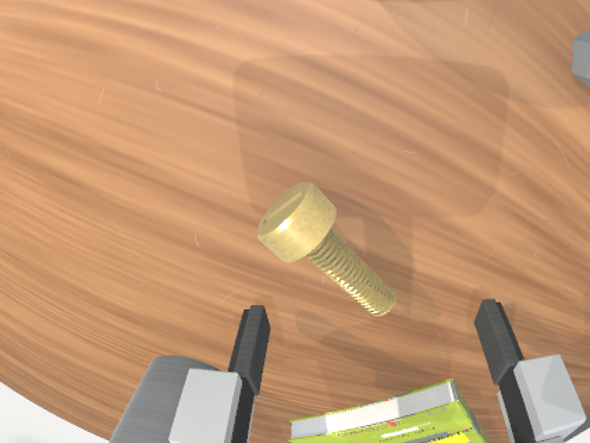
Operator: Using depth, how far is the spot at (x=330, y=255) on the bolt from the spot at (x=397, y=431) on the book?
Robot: 0.157m
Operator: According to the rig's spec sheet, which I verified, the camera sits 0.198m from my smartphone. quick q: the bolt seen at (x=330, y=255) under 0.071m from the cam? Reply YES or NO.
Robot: NO
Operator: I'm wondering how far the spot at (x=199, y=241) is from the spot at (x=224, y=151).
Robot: 0.039m
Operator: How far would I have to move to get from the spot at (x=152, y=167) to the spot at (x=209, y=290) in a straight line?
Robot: 0.057m
